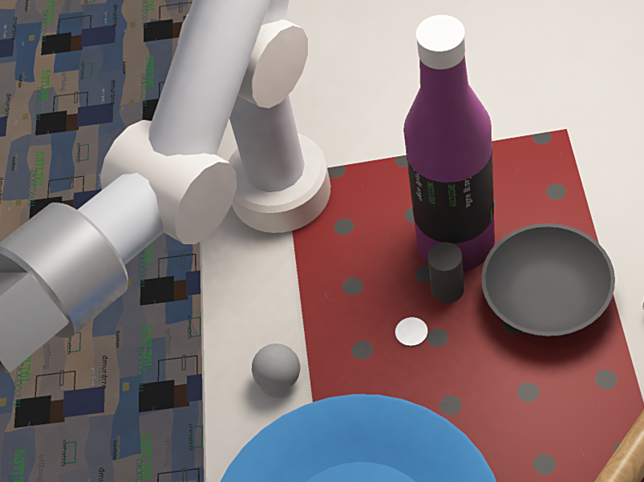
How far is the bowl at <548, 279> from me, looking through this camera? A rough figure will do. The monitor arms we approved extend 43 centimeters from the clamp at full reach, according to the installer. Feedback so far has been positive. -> Around 96 centimeters
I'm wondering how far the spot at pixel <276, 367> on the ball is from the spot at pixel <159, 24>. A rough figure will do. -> Around 158 centimeters
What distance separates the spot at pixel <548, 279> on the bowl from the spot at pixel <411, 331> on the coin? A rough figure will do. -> Around 11 centimeters
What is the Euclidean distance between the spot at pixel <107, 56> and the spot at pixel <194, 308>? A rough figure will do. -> Around 58 centimeters
